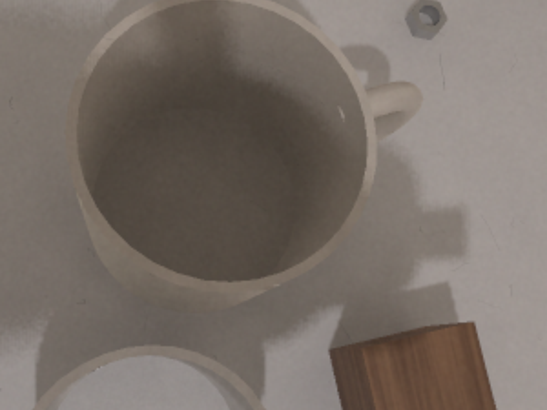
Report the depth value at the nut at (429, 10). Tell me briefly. 35.3cm, roughly.
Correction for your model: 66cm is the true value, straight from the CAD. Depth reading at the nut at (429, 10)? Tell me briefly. According to the information above, 66cm.
